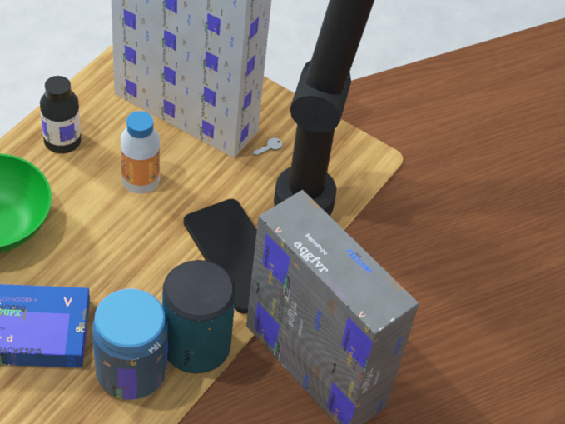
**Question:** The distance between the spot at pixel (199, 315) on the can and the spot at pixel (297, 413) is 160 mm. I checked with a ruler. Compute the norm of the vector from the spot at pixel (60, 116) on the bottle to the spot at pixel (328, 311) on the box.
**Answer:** 439 mm

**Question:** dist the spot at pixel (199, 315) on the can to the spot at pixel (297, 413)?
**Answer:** 160 mm

